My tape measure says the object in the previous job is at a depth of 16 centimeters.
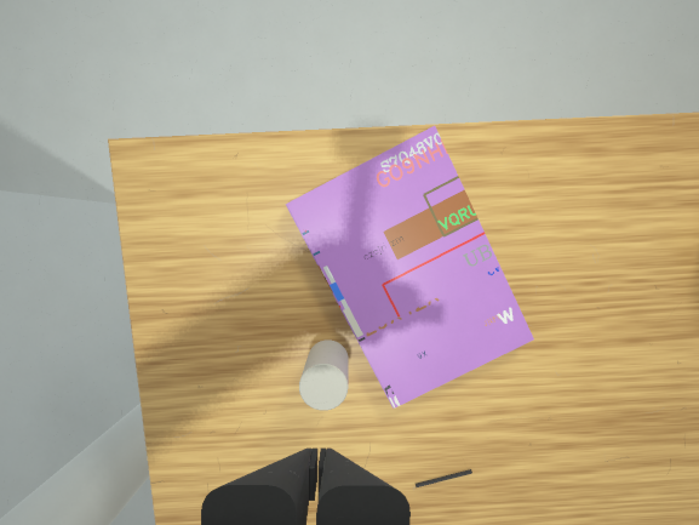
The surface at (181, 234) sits 30.8 centimeters from the camera.
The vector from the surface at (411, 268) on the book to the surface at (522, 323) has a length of 9.4 centimeters.
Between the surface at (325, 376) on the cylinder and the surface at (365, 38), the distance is 94.4 centimeters.
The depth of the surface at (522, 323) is 29.8 centimeters.
